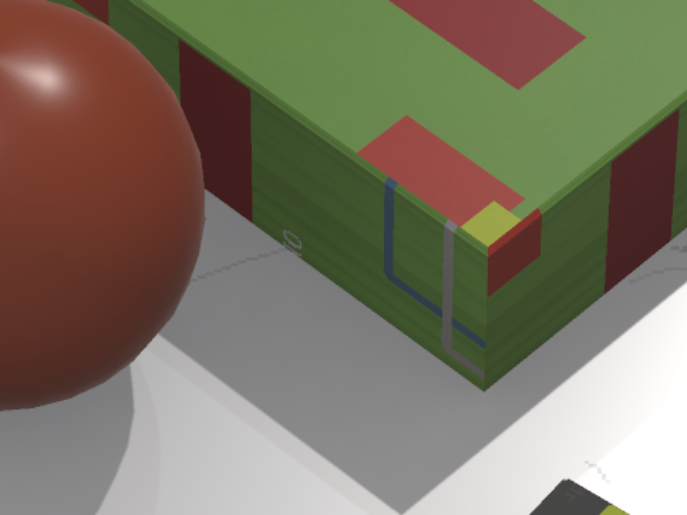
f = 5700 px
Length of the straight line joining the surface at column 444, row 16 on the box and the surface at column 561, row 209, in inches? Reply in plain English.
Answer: The vector from the surface at column 444, row 16 on the box to the surface at column 561, row 209 has a length of 1.5 in.
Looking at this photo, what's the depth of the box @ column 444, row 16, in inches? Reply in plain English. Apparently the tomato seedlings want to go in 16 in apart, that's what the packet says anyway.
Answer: Measured from the camera, the box @ column 444, row 16 is 31.4 in away.
